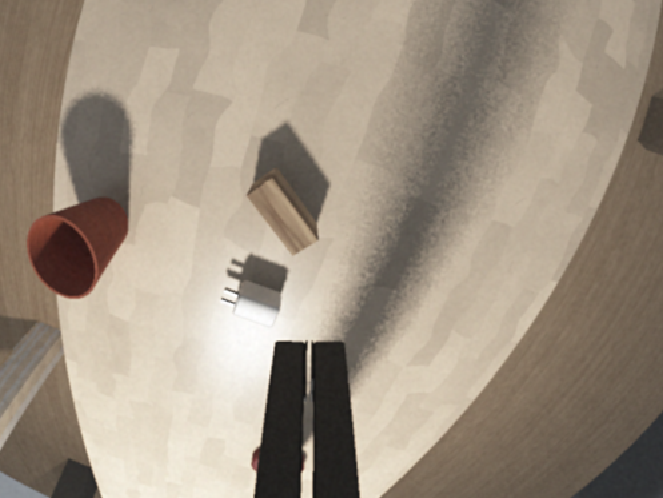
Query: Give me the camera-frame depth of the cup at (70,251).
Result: 28.7cm
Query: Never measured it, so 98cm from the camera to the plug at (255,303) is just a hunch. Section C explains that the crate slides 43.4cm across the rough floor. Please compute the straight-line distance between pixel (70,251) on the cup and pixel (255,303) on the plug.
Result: 20.4cm
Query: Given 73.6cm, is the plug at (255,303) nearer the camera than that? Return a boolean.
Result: True
